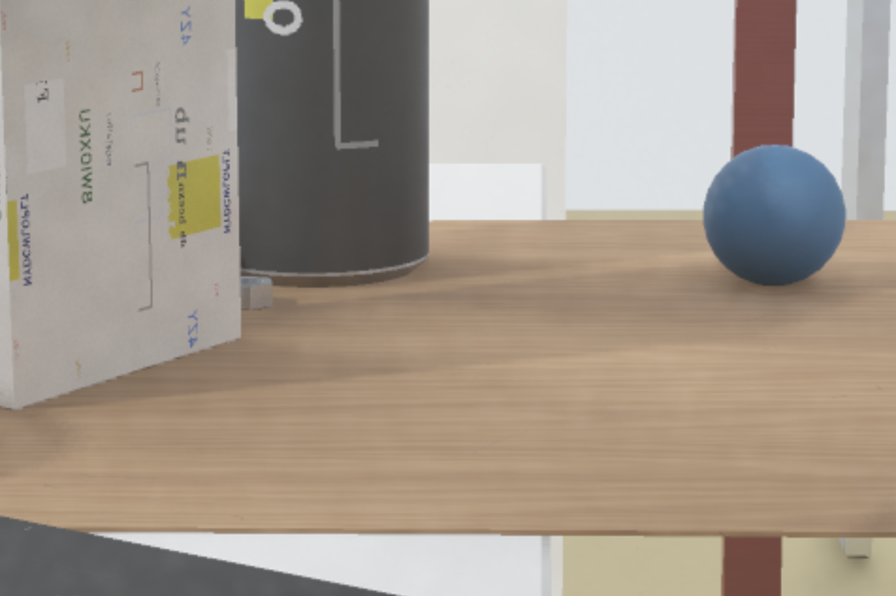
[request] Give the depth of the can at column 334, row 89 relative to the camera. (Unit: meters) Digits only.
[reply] 0.738
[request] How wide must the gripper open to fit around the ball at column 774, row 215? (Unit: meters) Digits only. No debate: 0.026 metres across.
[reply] 0.026
